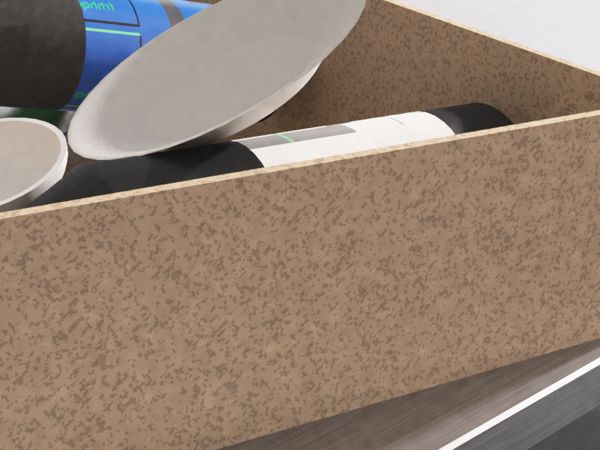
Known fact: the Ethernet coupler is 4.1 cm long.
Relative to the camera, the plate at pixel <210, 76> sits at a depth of 72.2 cm.
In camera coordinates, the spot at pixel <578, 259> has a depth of 64.3 cm.
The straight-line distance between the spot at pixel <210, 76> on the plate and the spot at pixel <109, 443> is 25.7 cm.
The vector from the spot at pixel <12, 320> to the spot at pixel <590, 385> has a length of 29.8 cm.
